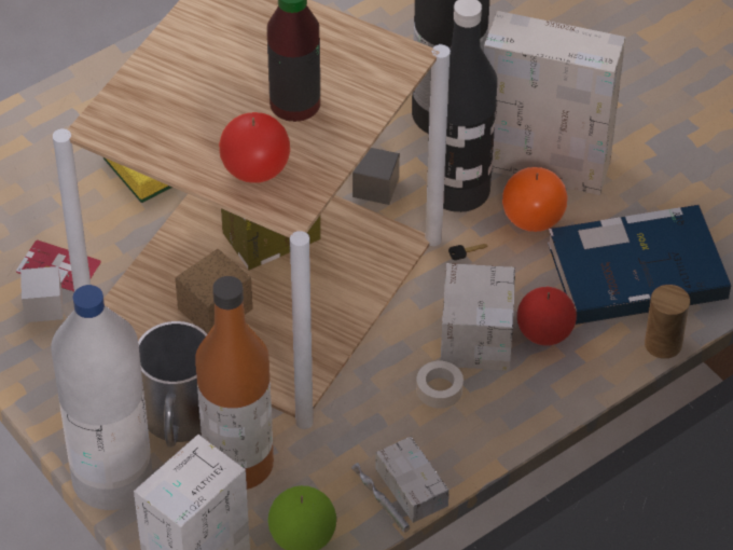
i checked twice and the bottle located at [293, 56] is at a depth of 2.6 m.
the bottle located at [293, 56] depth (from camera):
2.6 m.
